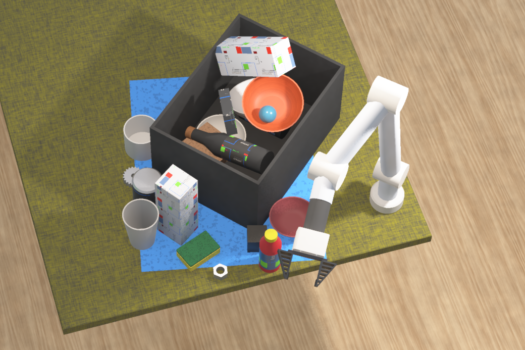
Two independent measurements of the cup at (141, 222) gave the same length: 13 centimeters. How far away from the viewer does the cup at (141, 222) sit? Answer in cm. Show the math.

True size ≈ 13.0 cm (given)
Opposite edges: (140, 198), (140, 249)
Size in pixels = 249 - 198 = 51 px
Focal length ≈ 1720 px
Depth = focal length × true size / size in pixels = 1720 × 13.0 / 51 = 438.4 cm
